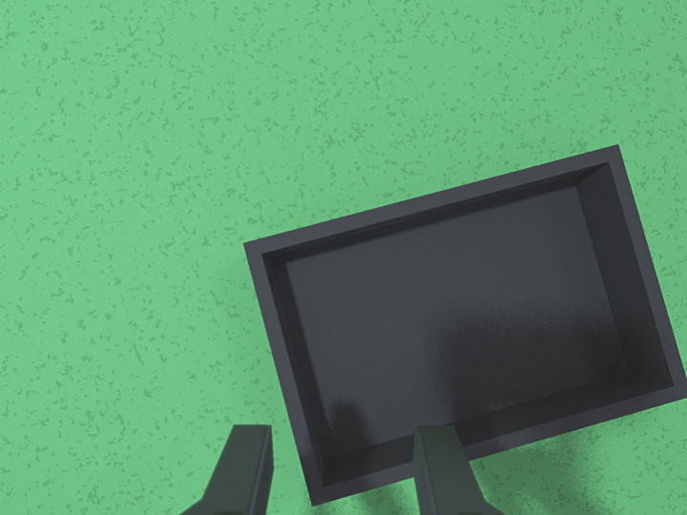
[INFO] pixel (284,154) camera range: 246 mm
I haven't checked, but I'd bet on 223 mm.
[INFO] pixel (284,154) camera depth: 246 mm
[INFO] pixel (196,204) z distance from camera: 244 mm
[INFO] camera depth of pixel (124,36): 246 mm
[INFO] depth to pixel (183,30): 247 mm
